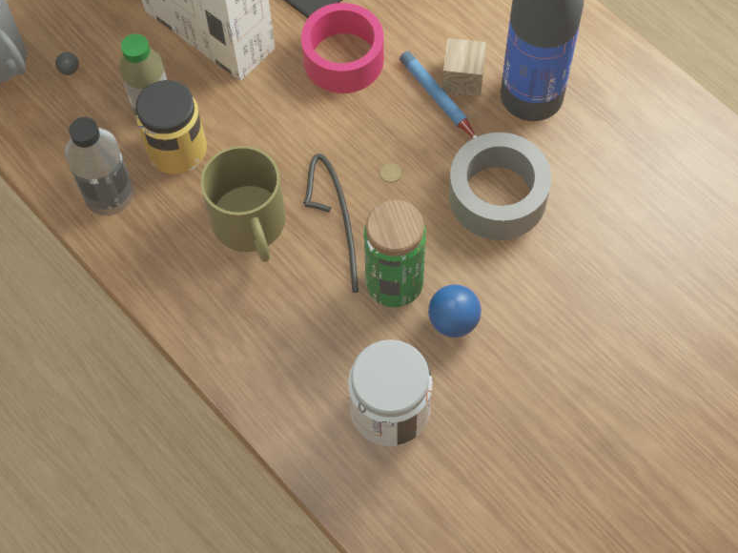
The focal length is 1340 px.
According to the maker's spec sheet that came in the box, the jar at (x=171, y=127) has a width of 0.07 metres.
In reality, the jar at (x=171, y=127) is 0.07 metres wide.
